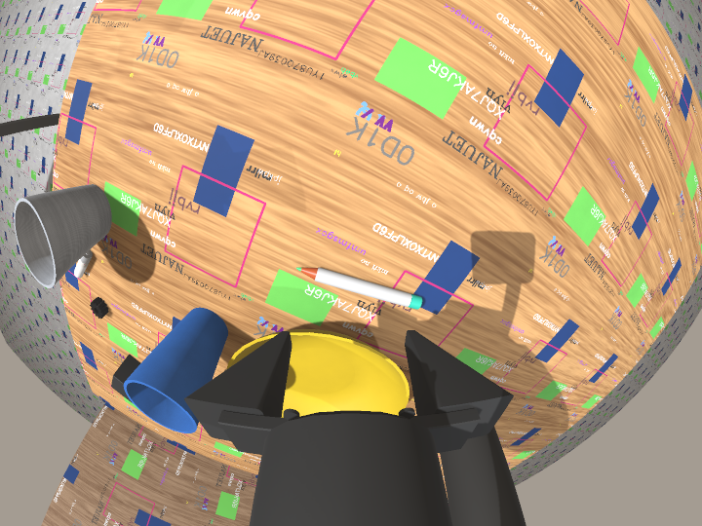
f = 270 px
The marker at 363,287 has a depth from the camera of 8.7 inches.
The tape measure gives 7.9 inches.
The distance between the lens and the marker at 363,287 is 7.9 inches.
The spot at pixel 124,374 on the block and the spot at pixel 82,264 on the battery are 5.8 inches apart.
